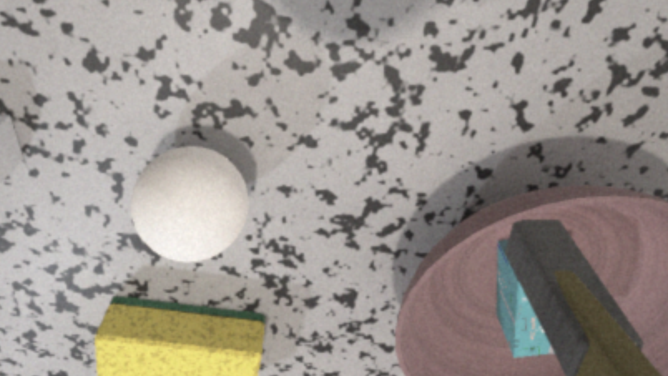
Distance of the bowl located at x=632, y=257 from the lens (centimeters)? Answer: 30.1 cm
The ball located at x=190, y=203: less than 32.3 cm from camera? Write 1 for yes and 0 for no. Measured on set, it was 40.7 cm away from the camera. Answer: 0
